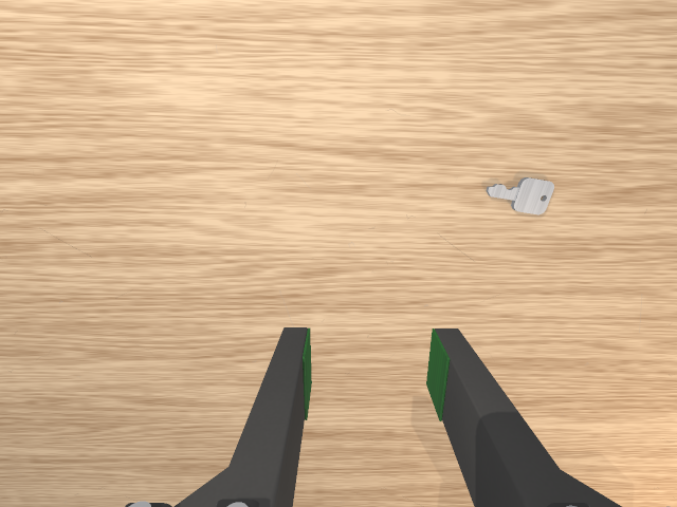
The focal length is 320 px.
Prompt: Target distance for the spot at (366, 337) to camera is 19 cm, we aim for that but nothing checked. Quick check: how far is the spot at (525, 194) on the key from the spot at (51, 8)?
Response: 29 cm.

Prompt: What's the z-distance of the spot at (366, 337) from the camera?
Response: 25 cm.

